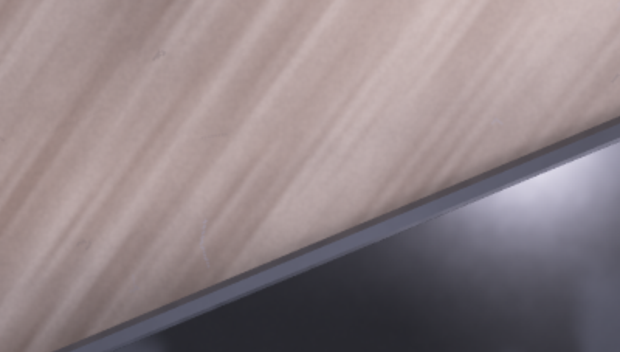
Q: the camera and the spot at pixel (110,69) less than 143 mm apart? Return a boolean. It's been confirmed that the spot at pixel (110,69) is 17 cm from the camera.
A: false
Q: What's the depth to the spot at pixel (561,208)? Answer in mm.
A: 163
